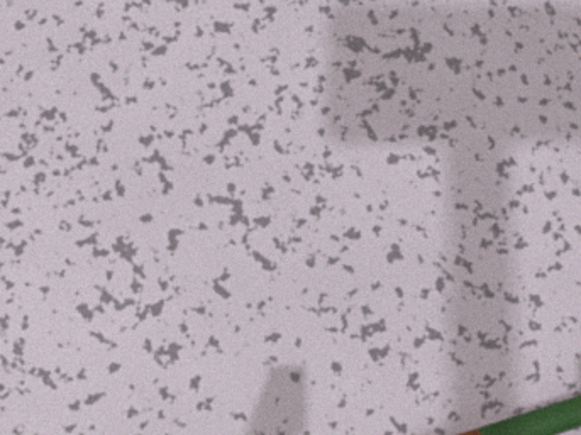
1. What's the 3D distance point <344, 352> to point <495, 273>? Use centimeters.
4.3cm
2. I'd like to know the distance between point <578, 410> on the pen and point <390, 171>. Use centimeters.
7.5cm
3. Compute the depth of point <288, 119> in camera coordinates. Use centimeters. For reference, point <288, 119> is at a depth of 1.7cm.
About 23.7cm, going by the photo. Is 1.7cm a typo?
